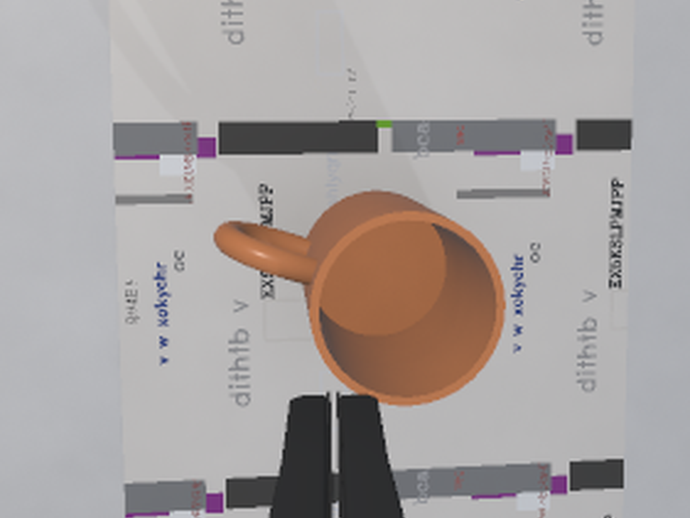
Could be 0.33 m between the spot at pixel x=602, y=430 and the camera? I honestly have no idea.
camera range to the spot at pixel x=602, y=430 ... 0.351 m
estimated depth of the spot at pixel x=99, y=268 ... 0.316 m
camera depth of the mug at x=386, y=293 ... 0.325 m
